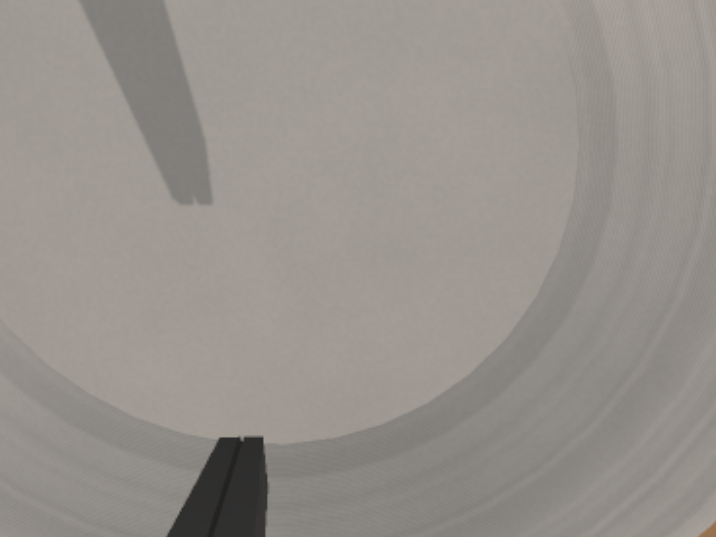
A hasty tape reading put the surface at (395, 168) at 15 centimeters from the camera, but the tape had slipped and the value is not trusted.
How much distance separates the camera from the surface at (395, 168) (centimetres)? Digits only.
11.6
